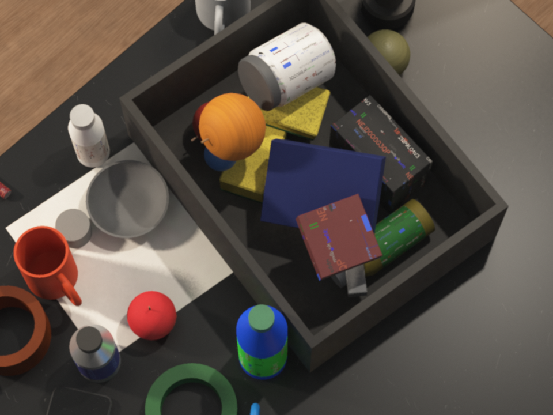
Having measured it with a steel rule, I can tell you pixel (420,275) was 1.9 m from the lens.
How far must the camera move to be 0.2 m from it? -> 1.7 m
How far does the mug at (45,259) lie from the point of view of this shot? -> roughly 2 m
